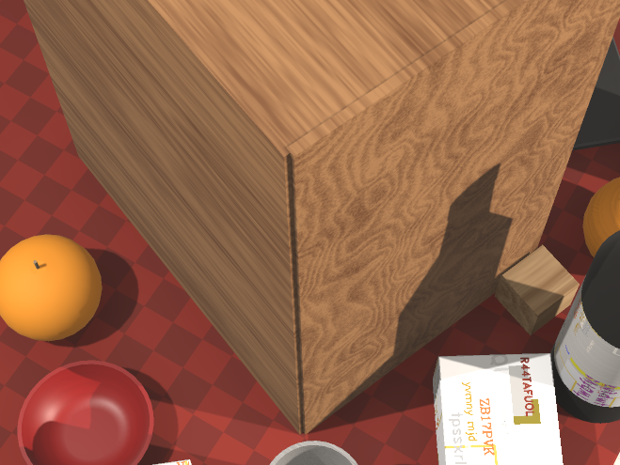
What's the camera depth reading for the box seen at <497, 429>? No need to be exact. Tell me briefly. That's 0.91 m.
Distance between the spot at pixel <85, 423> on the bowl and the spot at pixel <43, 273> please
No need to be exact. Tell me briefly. 0.12 m
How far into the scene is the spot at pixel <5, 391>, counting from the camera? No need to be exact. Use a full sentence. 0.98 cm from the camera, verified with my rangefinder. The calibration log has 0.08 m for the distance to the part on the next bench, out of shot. About 0.98 m, going by the photo. Is 0.98 cm a typo?
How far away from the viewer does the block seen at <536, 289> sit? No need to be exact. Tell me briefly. I'd say 0.97 m.
